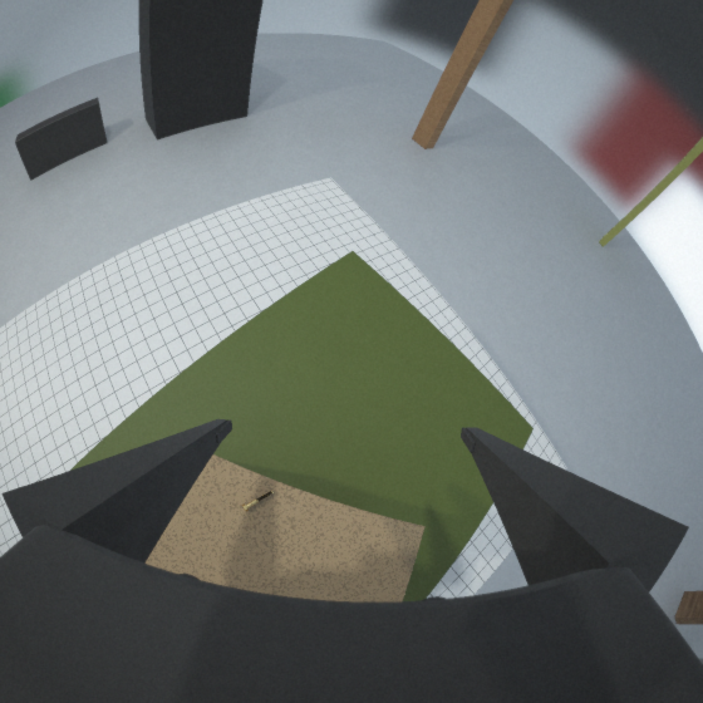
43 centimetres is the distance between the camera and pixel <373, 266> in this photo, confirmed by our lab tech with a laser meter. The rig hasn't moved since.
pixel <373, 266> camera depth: 43 centimetres
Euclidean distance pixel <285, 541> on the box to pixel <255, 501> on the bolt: 3 centimetres
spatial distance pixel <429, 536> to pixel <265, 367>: 25 centimetres
